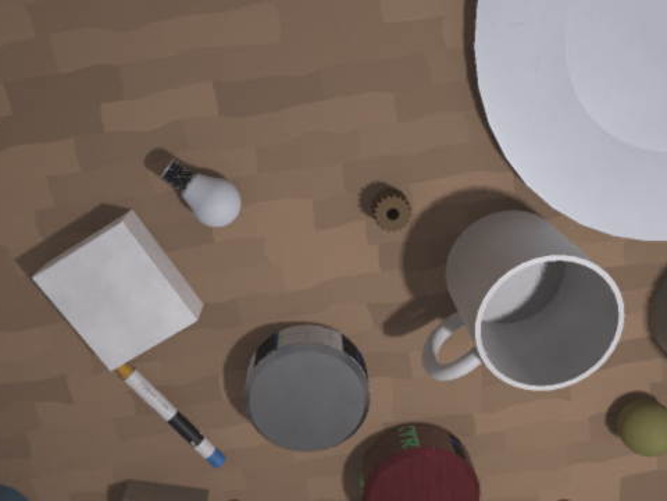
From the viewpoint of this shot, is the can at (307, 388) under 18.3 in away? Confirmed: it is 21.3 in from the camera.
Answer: no
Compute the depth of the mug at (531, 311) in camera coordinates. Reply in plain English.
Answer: That's 22.3 in.
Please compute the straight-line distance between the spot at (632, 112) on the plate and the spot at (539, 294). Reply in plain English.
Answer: Straight line: 6.5 in.
